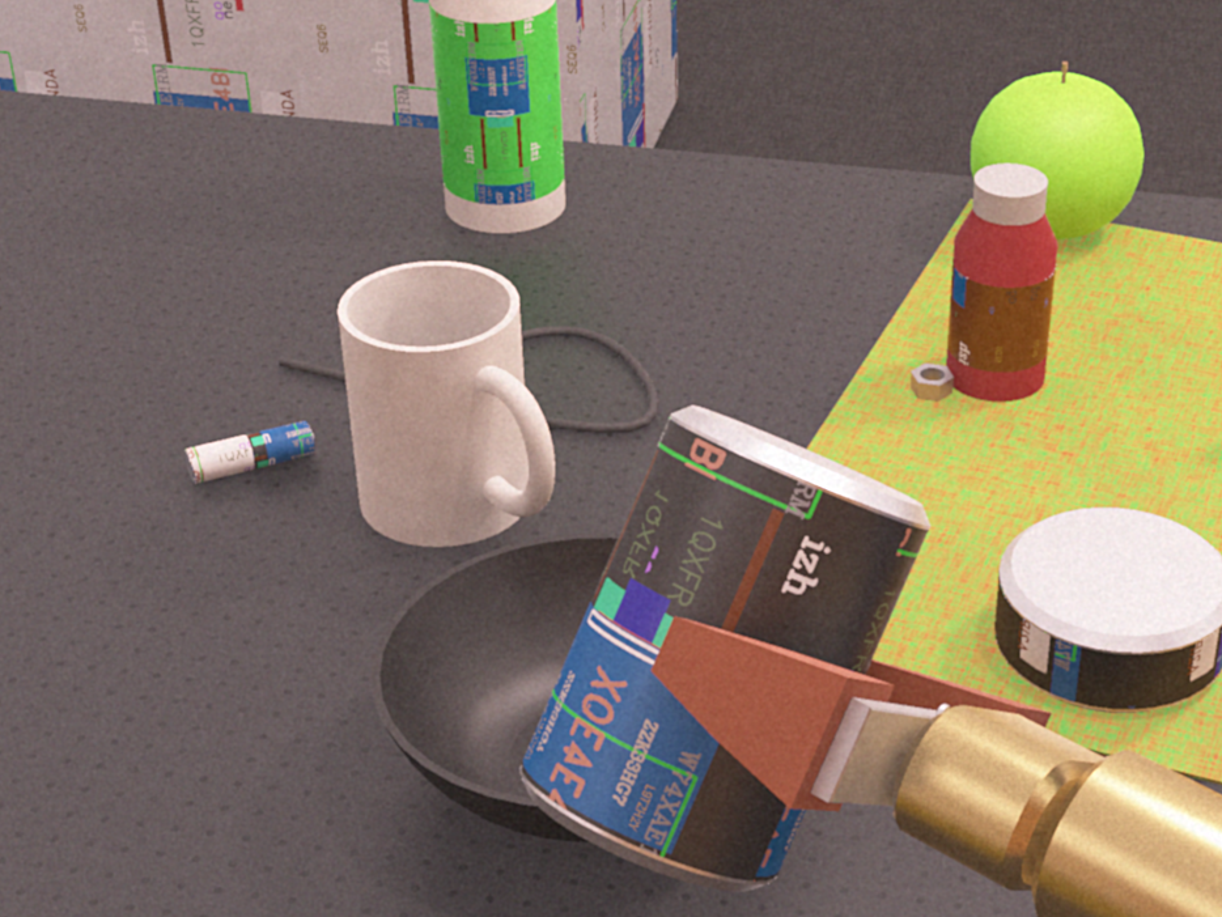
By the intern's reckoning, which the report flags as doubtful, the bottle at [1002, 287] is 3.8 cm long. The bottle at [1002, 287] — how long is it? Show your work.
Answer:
Distance from the camera ≈ 94.8 cm
Edges: (992, 400), (1012, 164)
Apparent size = √((1012 - 992)² + (400 - 164)²) = 237 px
Focal length ≈ 2250 px
Physical size = distance from the camera · apparent size / focal length = 94.8 · 237 / 2250 = 10.0 cm
